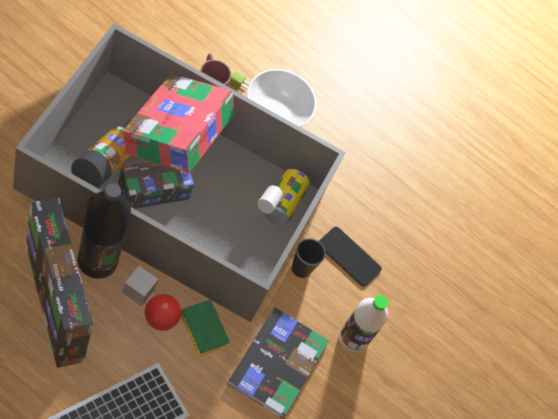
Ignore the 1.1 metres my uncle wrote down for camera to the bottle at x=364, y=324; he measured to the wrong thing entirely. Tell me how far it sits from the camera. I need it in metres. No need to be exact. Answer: 2.4 metres.
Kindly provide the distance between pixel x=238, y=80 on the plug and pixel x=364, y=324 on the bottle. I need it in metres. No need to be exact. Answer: 0.7 metres.
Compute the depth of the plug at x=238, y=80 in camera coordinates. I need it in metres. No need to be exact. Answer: 2.8 metres.
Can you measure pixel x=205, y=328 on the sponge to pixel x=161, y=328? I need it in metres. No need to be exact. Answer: 0.1 metres.
